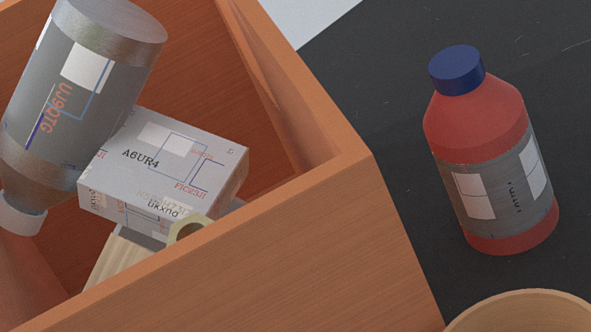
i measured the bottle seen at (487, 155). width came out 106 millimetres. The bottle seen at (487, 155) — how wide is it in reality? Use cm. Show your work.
Real size ≈ 10.6 cm (your figure)
No estimate is needed, so the answer is 10.6 cm.
